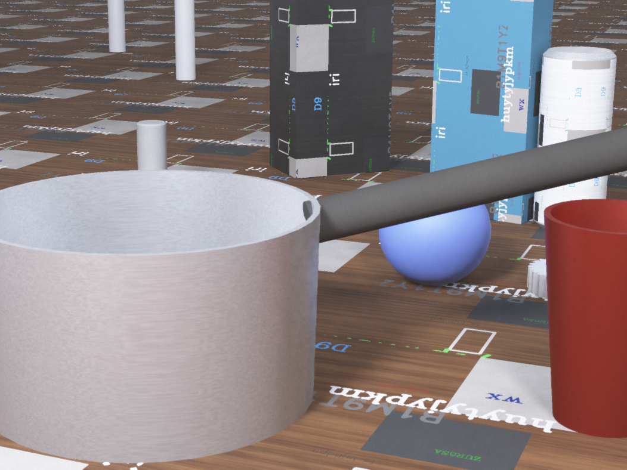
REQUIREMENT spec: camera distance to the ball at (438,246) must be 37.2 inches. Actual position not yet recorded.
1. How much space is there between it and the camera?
approx. 28.7 inches
